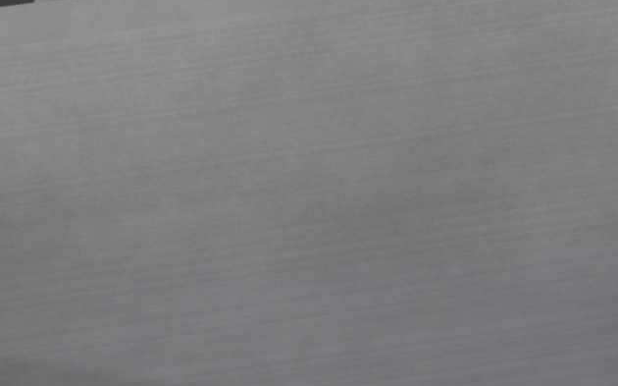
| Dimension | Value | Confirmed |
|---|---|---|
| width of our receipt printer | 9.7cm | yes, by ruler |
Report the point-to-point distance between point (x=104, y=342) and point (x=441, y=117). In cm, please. 9.2
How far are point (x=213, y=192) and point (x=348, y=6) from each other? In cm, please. 5.2
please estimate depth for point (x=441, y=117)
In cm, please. 38.6
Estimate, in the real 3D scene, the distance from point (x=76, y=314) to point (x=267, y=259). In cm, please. 4.4
